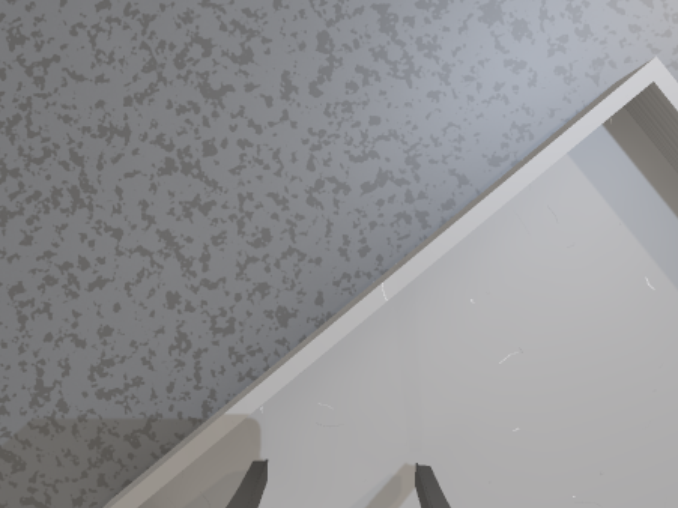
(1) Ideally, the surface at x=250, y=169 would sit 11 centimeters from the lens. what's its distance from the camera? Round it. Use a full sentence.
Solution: The distance from the camera to the surface at x=250, y=169 is 15 centimeters.
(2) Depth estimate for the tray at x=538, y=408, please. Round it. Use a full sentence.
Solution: The camera sees the tray at x=538, y=408 at a depth of 15 centimeters.
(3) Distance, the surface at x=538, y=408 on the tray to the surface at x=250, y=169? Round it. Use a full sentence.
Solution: As the crow flies, the surface at x=538, y=408 on the tray to the surface at x=250, y=169 is 12 centimeters.
